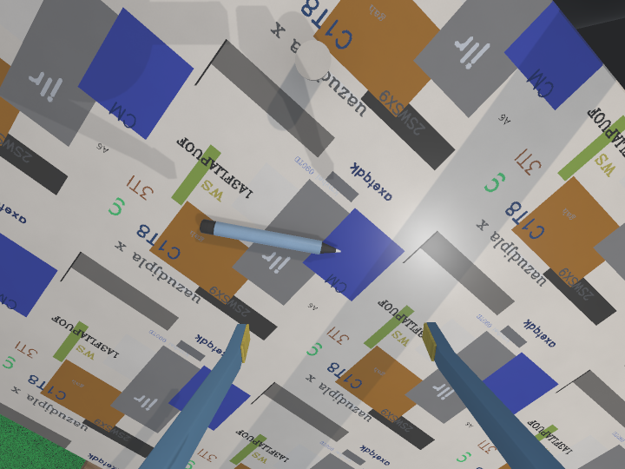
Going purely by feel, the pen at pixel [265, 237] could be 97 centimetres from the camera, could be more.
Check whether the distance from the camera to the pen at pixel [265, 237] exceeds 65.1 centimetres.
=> nope
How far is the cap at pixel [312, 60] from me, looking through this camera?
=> 21.5 centimetres
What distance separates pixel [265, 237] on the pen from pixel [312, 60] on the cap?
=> 12.6 centimetres
